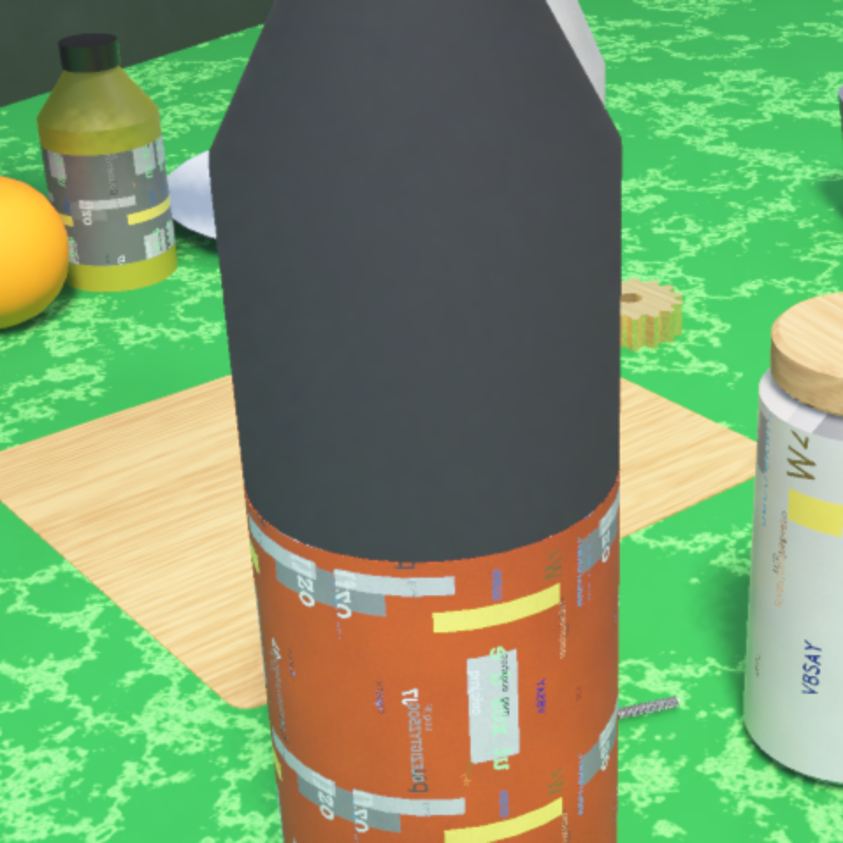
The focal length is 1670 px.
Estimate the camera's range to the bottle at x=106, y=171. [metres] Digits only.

0.862

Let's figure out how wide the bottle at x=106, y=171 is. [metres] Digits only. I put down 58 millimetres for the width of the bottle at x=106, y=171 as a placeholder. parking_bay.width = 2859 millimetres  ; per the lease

0.061

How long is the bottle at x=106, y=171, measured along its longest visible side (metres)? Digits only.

0.133

